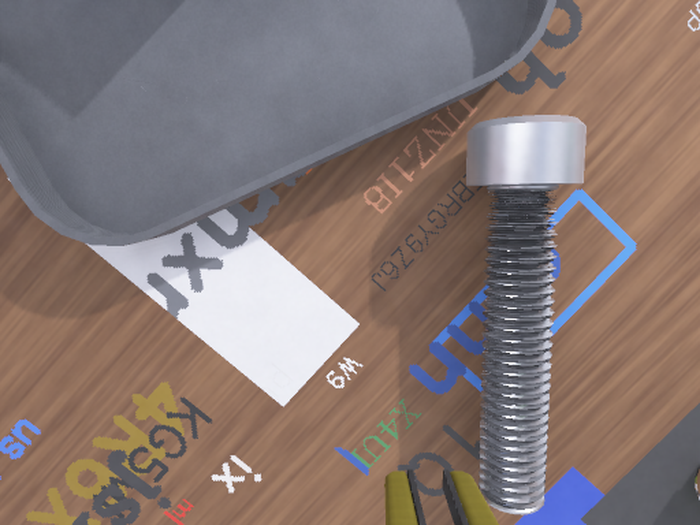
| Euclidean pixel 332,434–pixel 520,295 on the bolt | 0.077 meters. |
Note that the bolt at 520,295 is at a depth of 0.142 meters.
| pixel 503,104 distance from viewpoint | 0.159 meters. |
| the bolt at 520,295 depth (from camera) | 0.142 meters. |
